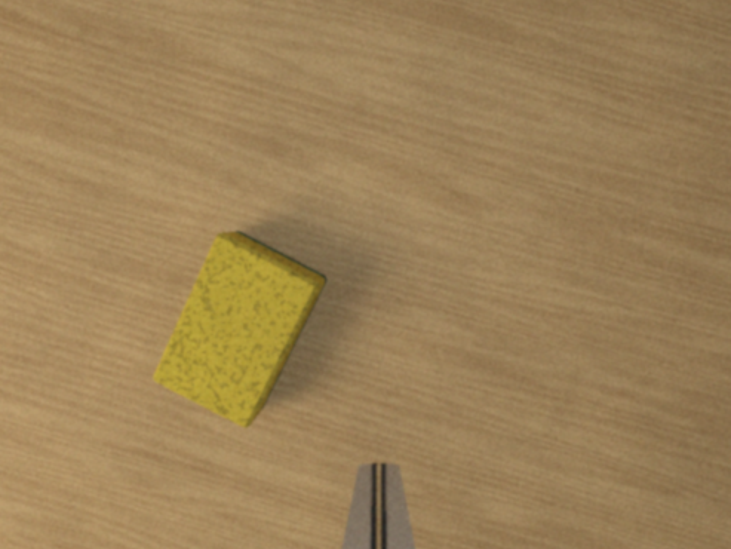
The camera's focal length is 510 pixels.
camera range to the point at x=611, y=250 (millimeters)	255
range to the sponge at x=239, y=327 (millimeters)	251
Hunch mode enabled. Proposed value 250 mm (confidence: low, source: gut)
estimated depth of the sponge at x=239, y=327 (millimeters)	251
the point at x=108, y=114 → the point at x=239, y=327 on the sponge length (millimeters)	132
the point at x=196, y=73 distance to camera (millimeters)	265
